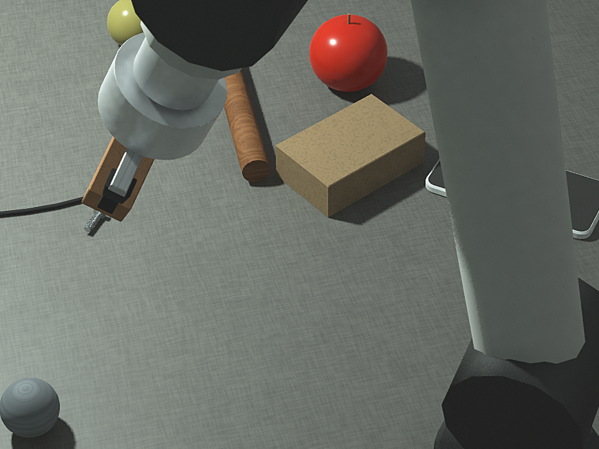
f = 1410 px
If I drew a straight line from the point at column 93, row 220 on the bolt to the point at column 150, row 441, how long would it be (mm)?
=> 232
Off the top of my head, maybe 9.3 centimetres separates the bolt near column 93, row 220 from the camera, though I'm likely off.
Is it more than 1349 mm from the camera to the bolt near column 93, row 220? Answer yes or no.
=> No
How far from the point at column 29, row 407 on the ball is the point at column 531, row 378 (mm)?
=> 361
